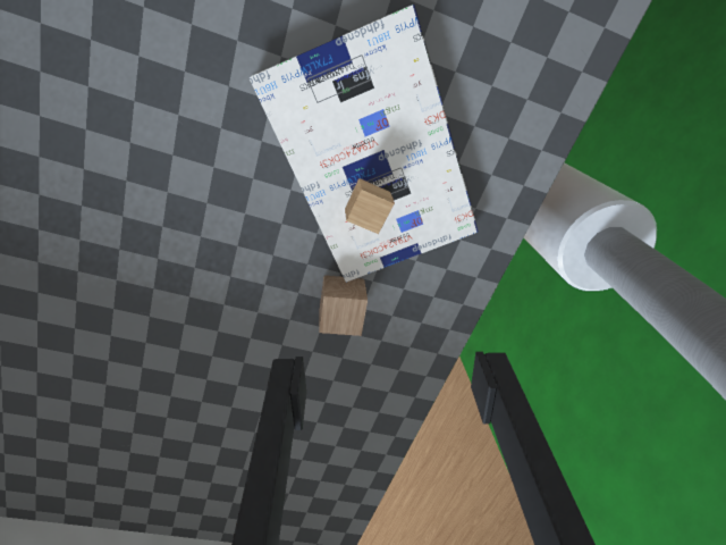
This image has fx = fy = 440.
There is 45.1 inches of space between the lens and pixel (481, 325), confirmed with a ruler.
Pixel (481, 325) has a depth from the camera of 45.1 inches.
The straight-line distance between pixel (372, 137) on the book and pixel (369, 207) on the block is 2.1 inches.
